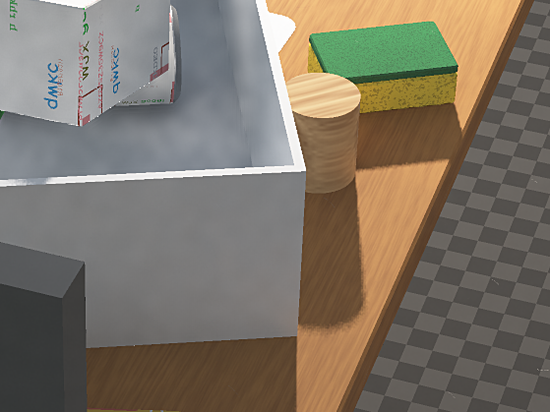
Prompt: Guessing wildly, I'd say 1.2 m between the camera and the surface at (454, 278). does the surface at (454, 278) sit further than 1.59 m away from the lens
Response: yes

